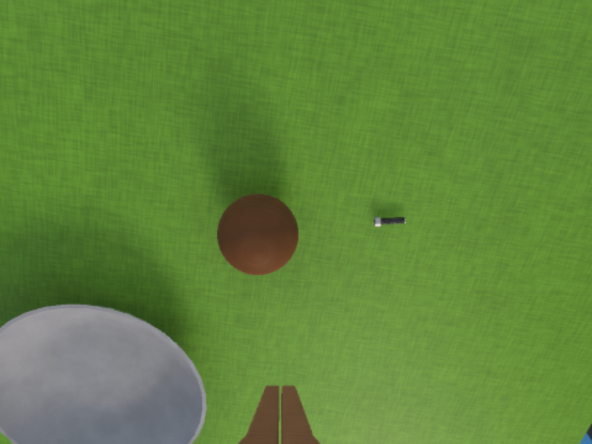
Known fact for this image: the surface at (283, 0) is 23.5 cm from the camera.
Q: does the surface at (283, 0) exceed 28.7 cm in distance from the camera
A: No.
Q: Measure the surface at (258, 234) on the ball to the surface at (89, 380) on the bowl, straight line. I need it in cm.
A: 17 cm.
